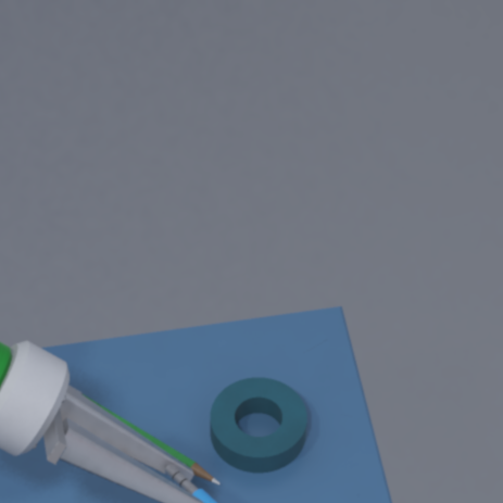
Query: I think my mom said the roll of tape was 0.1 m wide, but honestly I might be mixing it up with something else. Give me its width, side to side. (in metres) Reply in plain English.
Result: Probably around 0.06 m.
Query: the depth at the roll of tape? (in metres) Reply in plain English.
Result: It's roughly 1.43 m from the lens.
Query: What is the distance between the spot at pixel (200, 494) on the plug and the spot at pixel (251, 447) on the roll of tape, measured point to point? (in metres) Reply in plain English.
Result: Straight line: 0.15 m.
